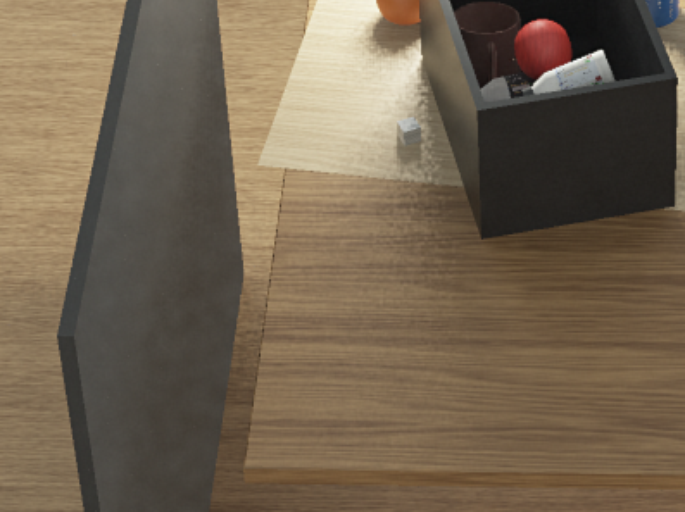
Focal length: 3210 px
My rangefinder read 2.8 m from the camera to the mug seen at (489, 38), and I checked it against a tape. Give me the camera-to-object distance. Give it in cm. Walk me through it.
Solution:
Distance from the camera = 280.0 cm (given)
So the depth is 280.0 cm.
